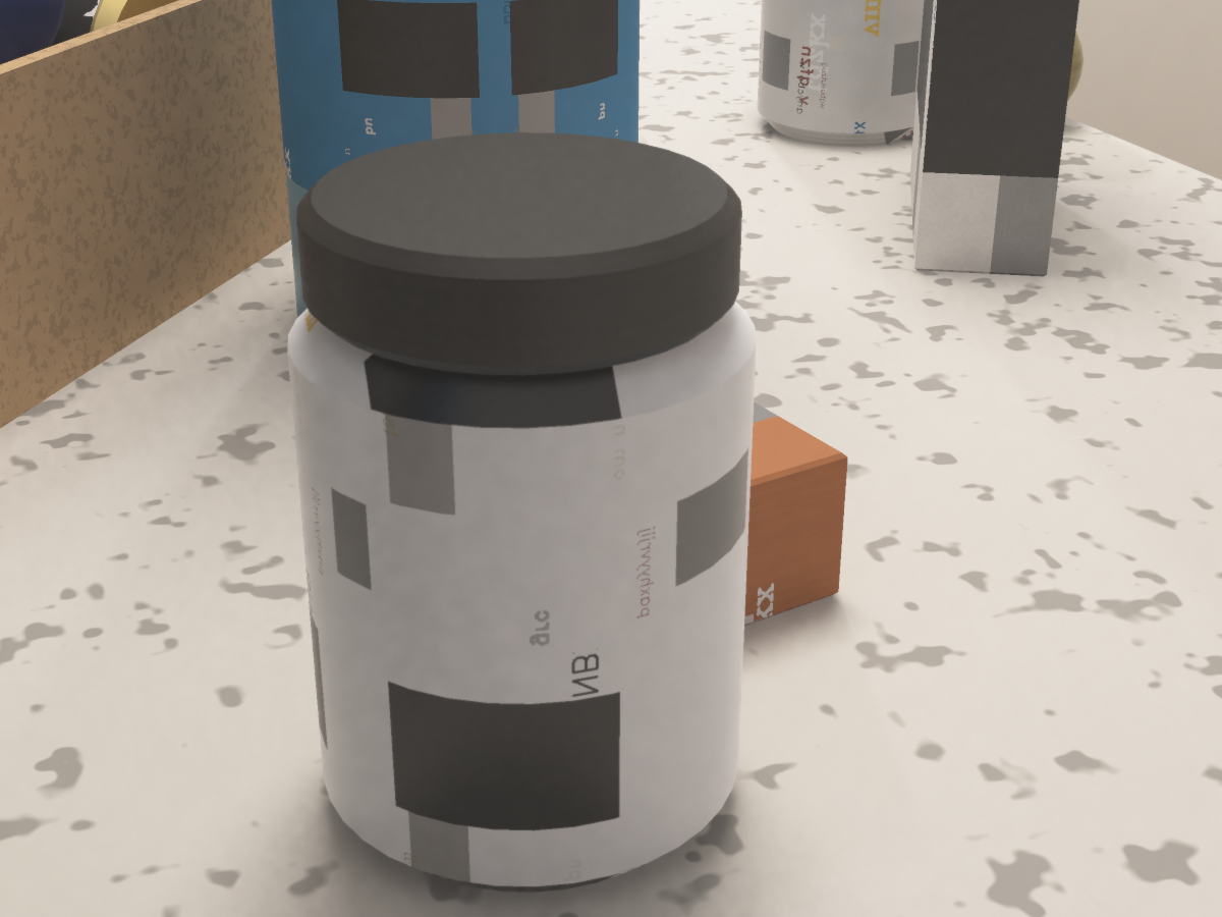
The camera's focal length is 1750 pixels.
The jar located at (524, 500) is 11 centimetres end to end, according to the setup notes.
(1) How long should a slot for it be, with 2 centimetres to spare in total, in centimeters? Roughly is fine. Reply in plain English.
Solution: It works out to 13 centimetres.
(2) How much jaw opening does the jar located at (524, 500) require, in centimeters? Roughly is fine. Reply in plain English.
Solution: The physical width of the jar located at (524, 500) comes out to 6 centimetres.
